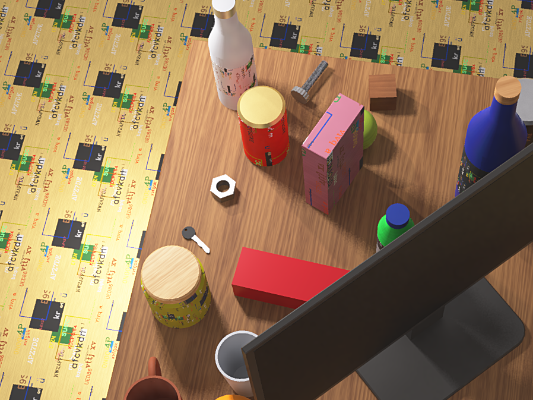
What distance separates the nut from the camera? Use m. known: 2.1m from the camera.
2.1
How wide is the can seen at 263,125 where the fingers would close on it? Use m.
0.08
